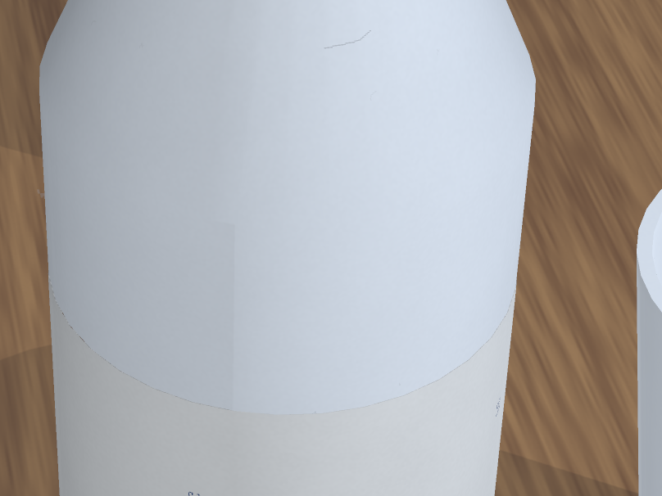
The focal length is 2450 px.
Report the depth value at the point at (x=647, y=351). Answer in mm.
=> Roughly 476 mm.
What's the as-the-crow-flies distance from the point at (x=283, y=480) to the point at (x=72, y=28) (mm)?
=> Roughly 77 mm.
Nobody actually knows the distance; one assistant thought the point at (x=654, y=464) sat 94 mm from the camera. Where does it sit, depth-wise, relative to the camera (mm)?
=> Roughly 491 mm.
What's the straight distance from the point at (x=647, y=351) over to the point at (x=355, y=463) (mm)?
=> Roughly 115 mm.
